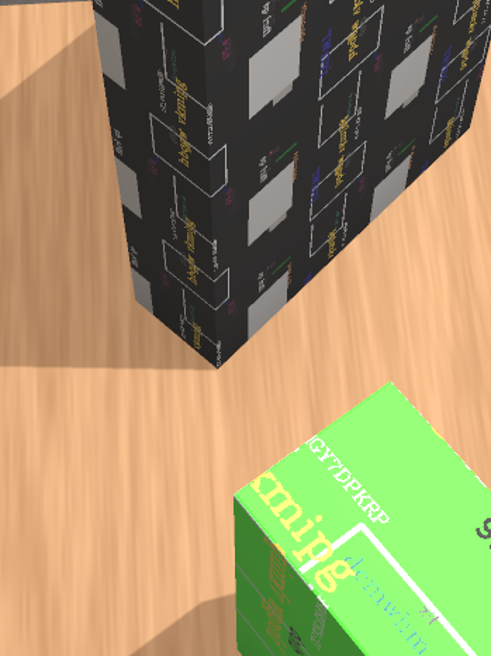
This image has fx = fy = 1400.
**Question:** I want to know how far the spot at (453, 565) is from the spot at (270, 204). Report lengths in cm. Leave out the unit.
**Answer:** 20.2

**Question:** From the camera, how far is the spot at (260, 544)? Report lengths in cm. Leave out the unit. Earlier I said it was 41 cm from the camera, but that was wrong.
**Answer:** 43.3

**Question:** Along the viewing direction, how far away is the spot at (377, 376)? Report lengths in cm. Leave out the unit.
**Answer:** 64.5

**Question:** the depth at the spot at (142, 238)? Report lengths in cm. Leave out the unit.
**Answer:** 59.9

